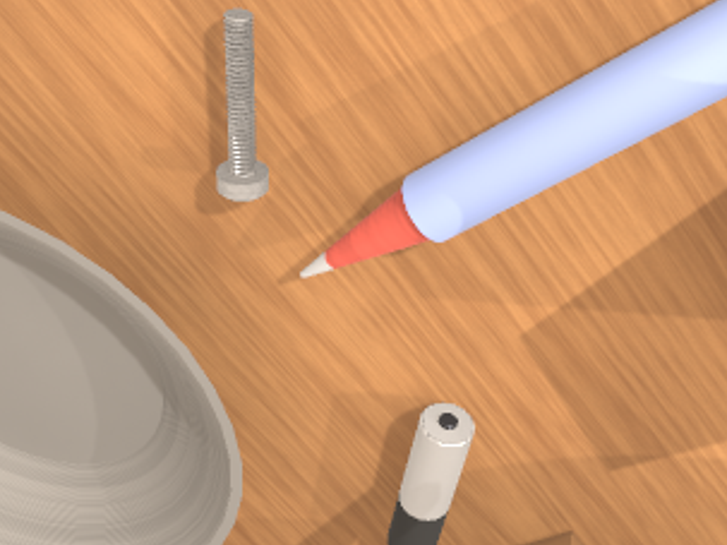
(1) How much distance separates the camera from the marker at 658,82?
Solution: The z-distance from the camera to the marker at 658,82 is 15.8 cm.
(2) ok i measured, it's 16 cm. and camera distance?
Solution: Relative to the camera, the marker at 658,82 sits at a depth of 16 cm.
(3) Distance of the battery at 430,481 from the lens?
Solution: The camera is separated from the battery at 430,481 by 24.3 cm.
